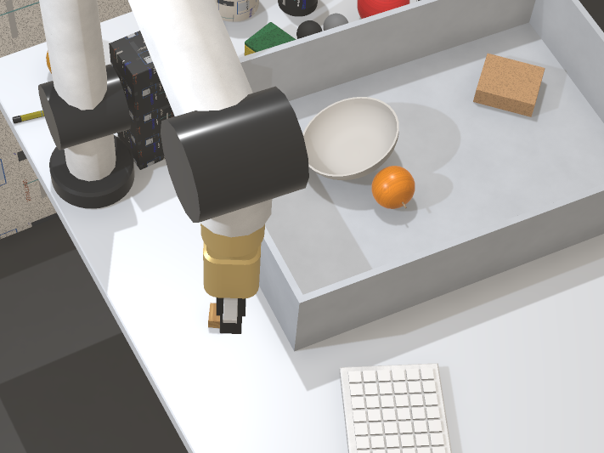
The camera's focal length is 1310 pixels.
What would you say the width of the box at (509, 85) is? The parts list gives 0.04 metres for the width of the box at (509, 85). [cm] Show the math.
True size = 4.0 cm (your figure)
Answer: 4.0 cm
